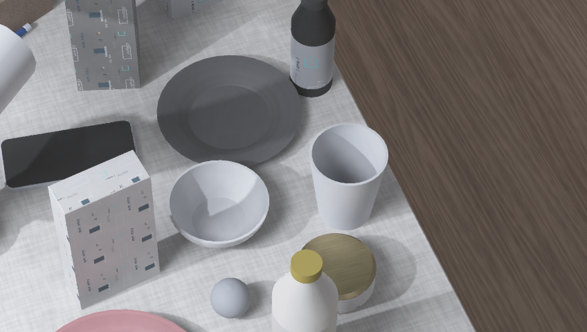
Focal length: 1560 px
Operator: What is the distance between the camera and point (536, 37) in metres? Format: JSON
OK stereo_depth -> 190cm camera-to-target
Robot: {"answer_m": 1.9}
